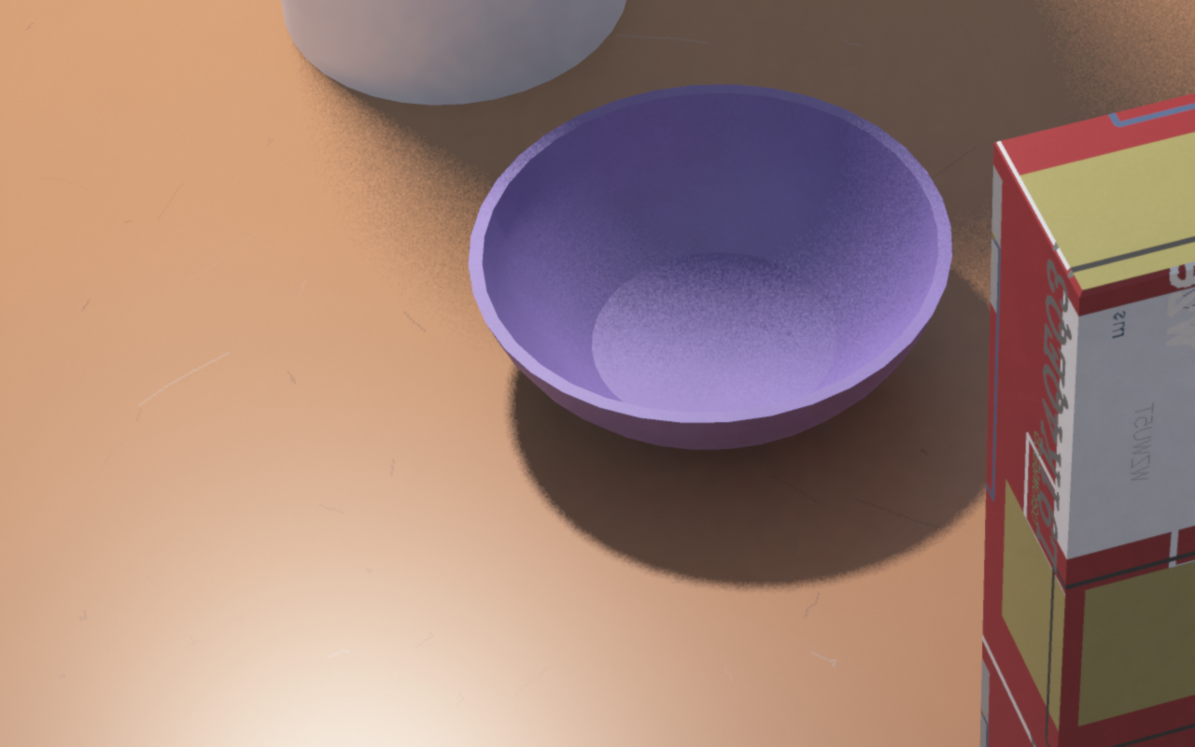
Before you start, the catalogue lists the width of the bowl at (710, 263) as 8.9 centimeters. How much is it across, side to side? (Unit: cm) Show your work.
True span = 8.9 cm (from the question)
No estimate is needed, so the answer is 8.9 cm.
